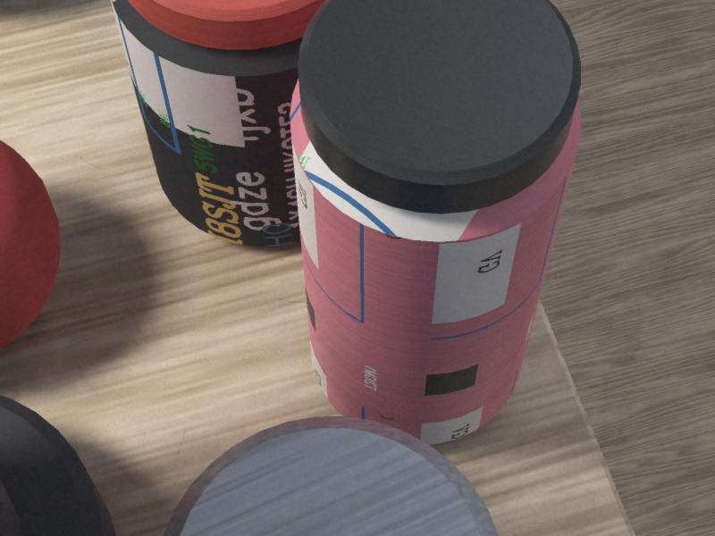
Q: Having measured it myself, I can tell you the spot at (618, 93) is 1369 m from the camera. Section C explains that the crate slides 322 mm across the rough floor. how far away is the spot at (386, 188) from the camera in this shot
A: 259 mm.
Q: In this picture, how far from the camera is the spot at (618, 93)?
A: It looks closer to 1369 mm, so I'd double-check that 1369 m.
